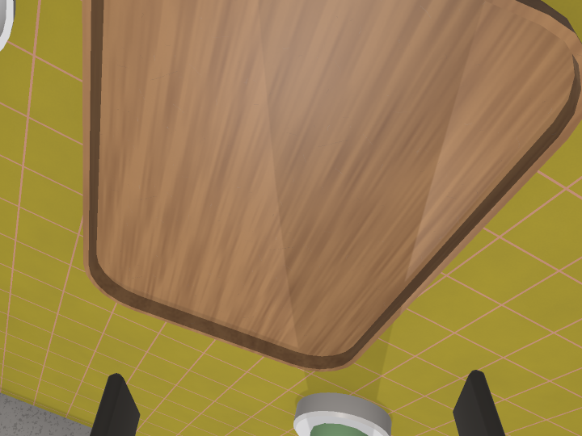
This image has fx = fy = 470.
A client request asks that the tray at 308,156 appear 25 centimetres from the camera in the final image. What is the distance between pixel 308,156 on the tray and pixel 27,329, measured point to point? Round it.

37 centimetres

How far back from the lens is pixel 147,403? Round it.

52 centimetres

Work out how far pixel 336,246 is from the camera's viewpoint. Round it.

28 centimetres

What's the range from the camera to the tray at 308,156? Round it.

24 centimetres

